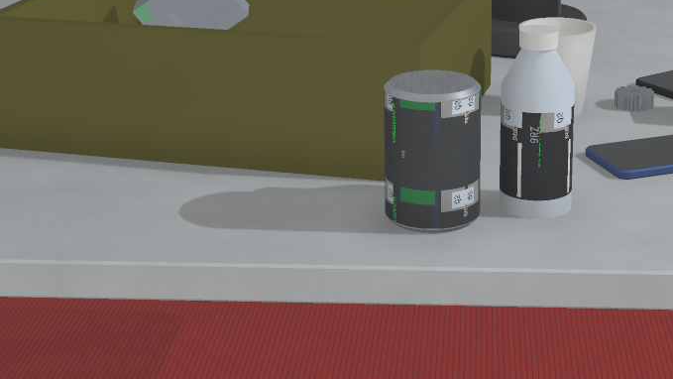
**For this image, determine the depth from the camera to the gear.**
Roughly 133.8 cm from the viewpoint.

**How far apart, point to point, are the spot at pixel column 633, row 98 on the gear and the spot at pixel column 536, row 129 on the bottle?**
~30.5 cm

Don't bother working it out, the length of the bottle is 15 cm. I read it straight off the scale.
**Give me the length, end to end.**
15 cm end to end.

